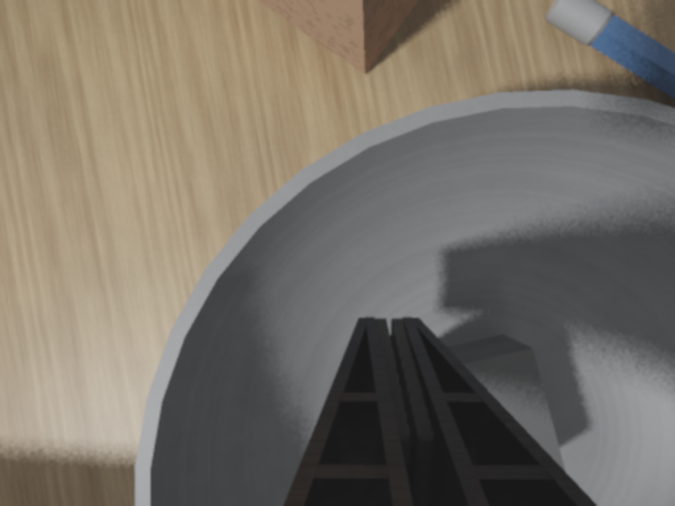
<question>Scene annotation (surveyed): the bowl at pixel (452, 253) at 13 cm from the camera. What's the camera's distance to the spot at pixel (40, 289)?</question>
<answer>Depth: 15 cm.</answer>
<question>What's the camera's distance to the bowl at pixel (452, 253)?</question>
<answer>The stated value is 13 cm.</answer>
